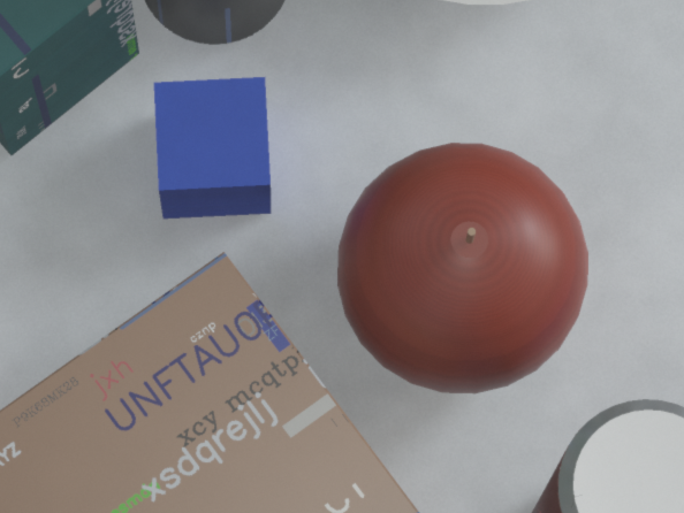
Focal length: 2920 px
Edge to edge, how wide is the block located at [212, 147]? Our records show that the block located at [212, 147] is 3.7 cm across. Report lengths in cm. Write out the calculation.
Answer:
Actual size = 3.7 cm (given)
Answer: 3.7 cm
